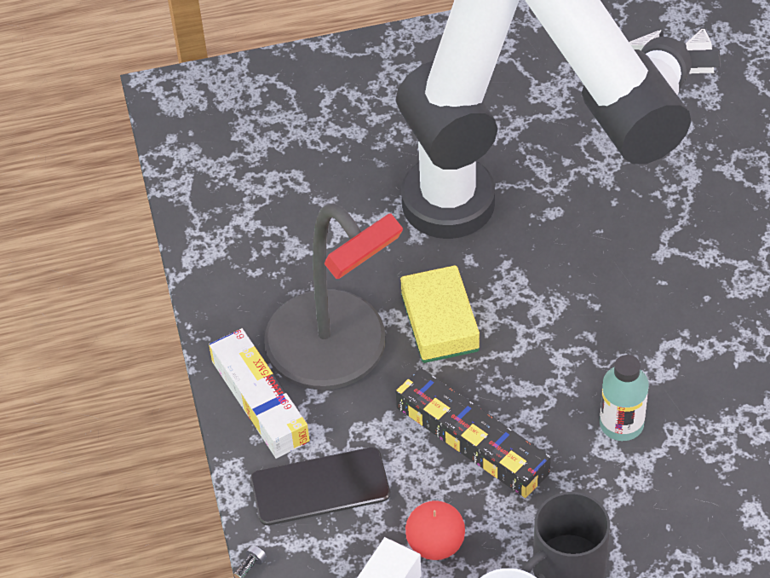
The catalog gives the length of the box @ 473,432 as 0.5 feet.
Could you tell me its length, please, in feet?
0.5 feet
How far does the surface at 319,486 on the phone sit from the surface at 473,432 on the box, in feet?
0.5 feet
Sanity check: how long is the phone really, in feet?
0.4 feet
